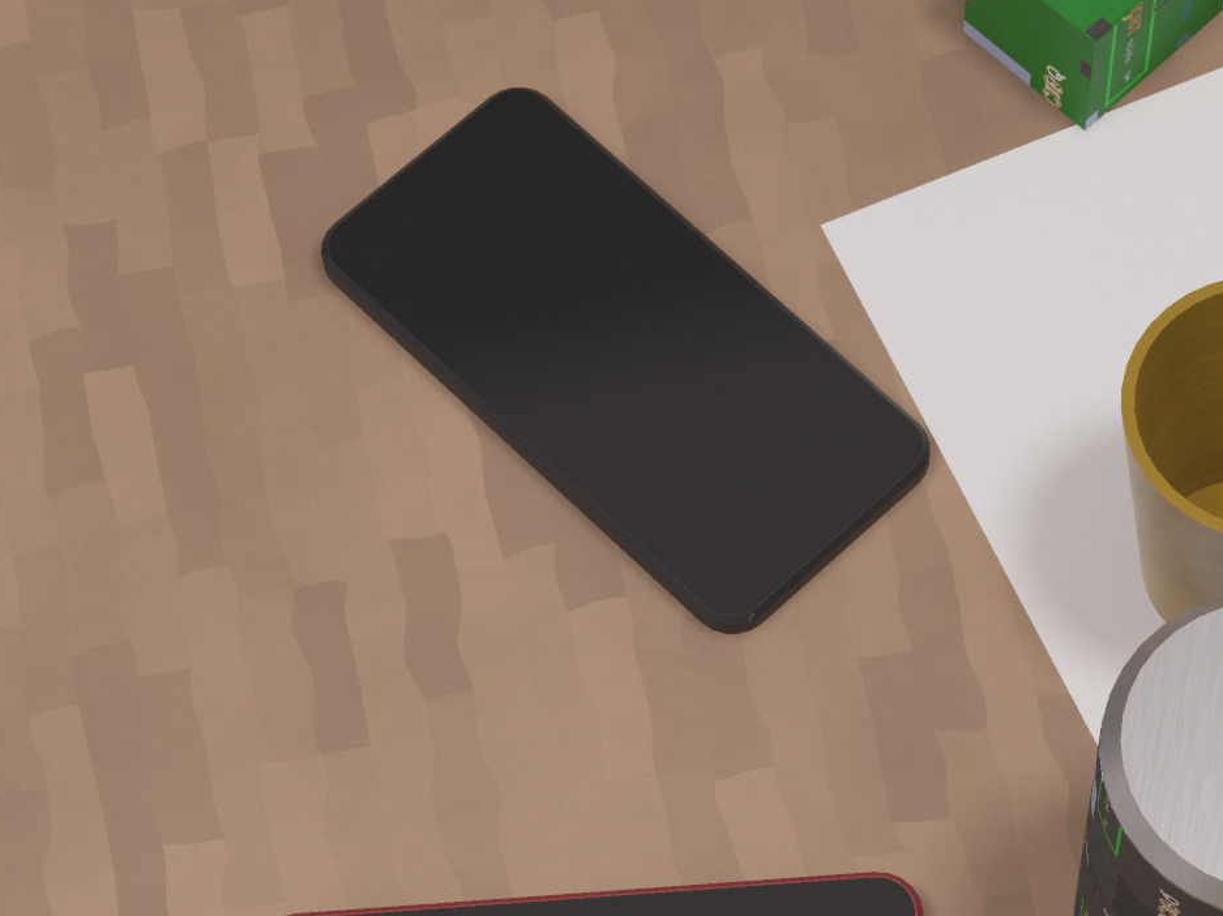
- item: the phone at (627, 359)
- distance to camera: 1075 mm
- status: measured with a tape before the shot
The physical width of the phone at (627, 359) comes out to 73 mm.
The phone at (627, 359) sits 1075 mm from the camera.
